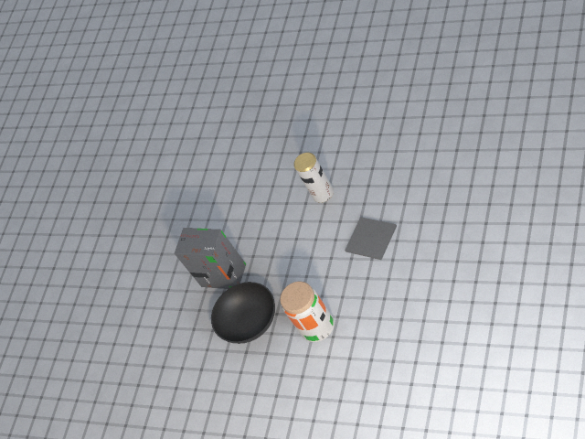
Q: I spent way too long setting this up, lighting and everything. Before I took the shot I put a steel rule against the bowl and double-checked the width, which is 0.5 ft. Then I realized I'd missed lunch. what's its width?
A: 0.5 ft
